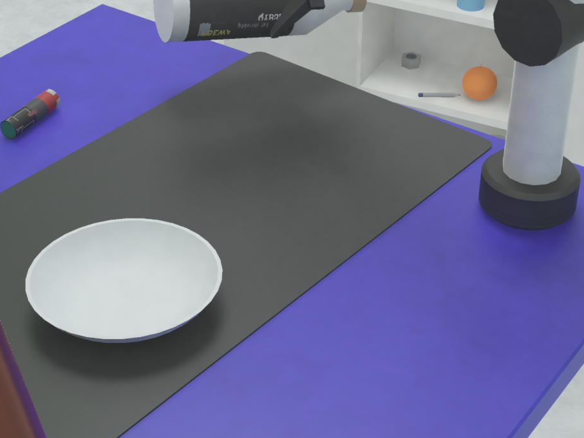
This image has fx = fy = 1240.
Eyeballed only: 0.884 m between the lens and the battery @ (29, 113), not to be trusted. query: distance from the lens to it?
1.106 m.
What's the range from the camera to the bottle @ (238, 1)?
1.097 m.
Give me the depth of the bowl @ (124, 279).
0.926 m.
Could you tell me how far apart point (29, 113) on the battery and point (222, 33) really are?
0.187 m.
